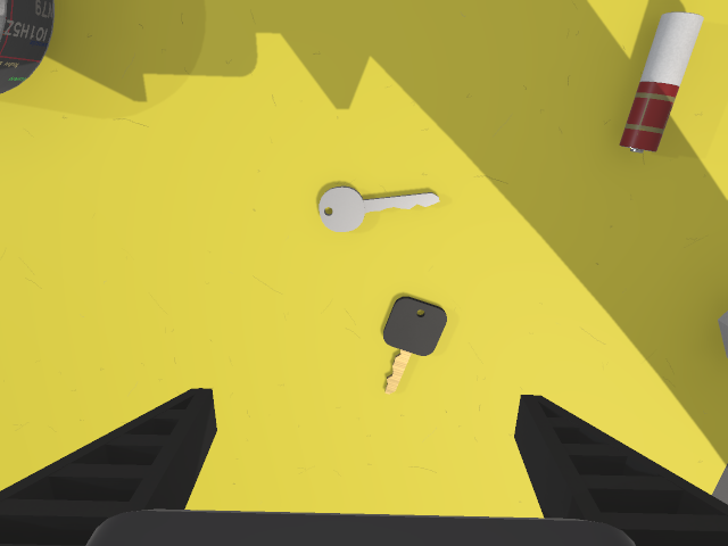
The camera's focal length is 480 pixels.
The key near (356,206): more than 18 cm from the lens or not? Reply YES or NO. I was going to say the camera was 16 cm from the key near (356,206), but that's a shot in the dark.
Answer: YES.
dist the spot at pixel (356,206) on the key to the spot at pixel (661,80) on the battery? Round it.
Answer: Looks like 13 cm.
